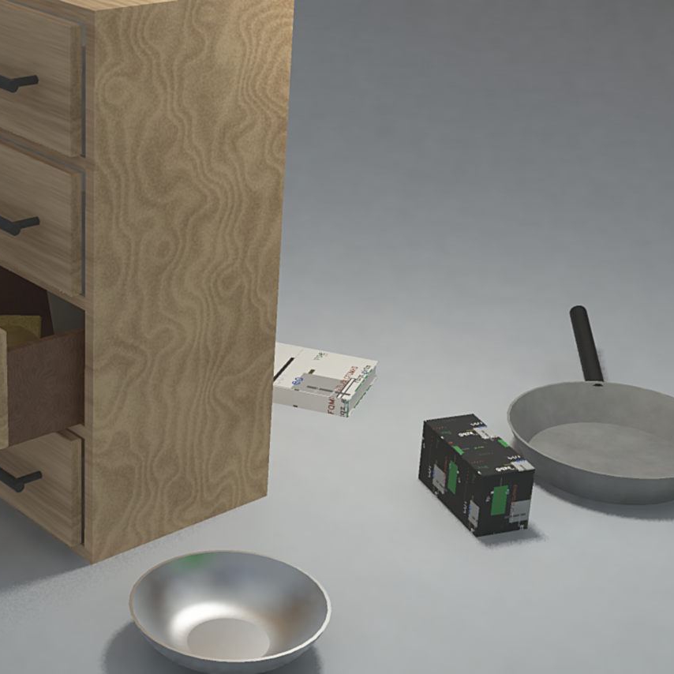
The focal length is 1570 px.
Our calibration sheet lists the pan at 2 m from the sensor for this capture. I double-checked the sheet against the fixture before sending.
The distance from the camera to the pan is 2 m.
